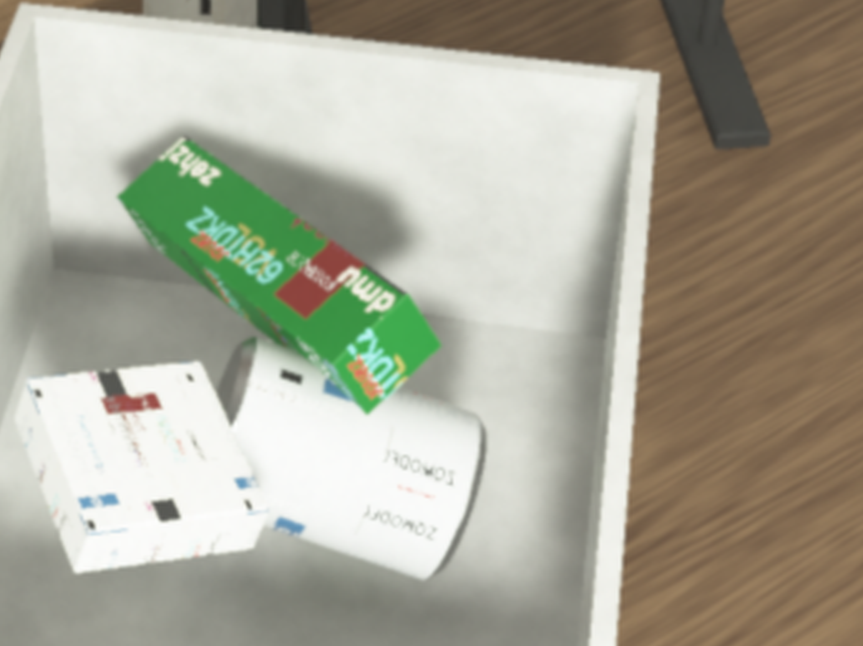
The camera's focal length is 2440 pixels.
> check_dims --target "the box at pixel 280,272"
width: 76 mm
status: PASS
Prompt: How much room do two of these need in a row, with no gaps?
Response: 152 mm

